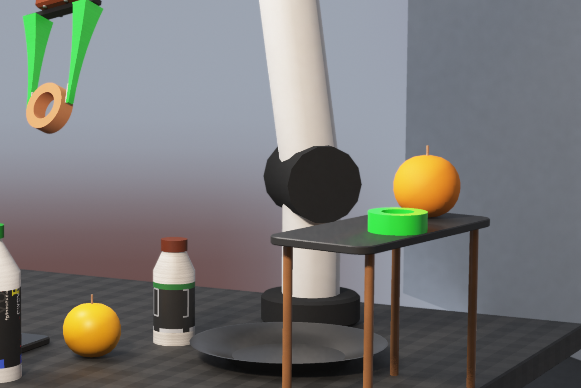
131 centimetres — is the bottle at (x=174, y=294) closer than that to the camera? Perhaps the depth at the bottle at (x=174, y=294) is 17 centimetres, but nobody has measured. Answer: No.
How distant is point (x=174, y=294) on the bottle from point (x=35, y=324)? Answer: Around 22 centimetres.
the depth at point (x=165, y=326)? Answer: Around 201 centimetres.
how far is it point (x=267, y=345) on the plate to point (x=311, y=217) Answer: Around 17 centimetres.
